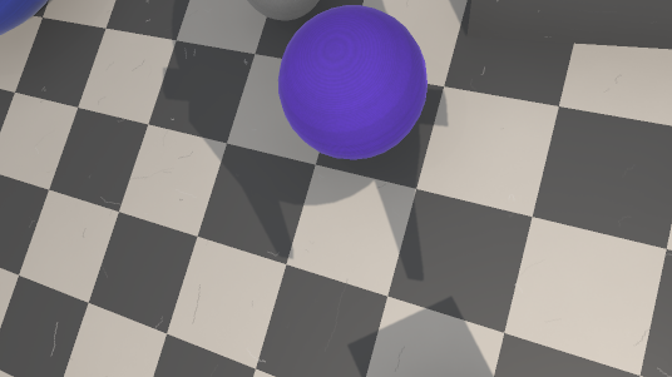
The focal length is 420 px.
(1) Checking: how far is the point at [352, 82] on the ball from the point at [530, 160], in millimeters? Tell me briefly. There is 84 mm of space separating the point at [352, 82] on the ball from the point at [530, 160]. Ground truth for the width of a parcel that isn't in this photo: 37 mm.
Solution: 84 mm
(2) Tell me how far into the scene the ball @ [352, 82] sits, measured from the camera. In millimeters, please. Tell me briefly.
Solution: Depth: 134 mm.
